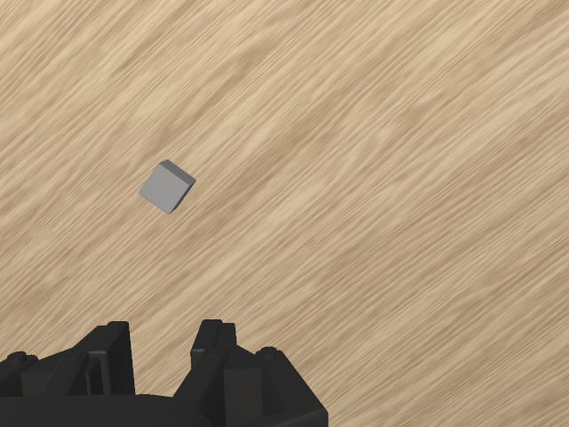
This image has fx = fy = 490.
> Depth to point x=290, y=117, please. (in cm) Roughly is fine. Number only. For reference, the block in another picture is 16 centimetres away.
28
